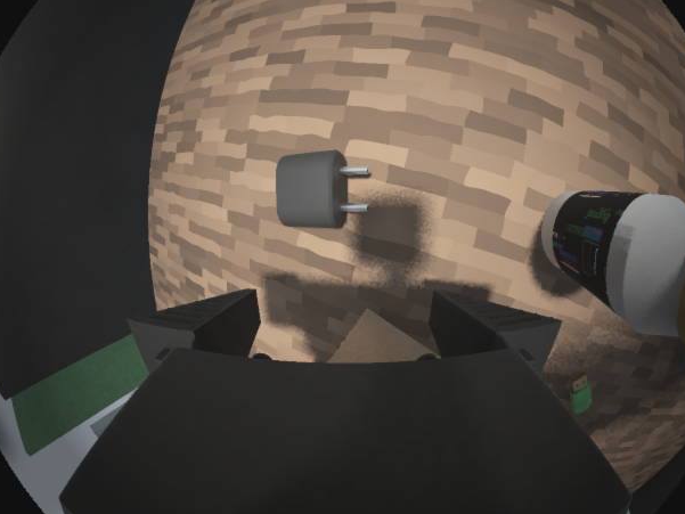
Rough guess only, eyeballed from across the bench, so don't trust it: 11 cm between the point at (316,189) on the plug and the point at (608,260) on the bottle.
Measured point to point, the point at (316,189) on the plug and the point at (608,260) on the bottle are 12.3 cm apart.
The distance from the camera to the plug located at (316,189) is 11.8 cm.
